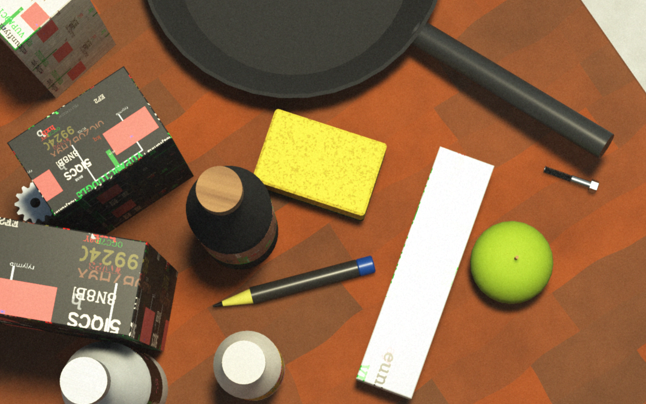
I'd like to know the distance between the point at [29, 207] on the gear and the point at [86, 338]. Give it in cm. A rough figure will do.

11 cm.

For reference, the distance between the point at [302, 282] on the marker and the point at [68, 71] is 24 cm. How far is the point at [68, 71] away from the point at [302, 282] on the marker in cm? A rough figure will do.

24 cm.

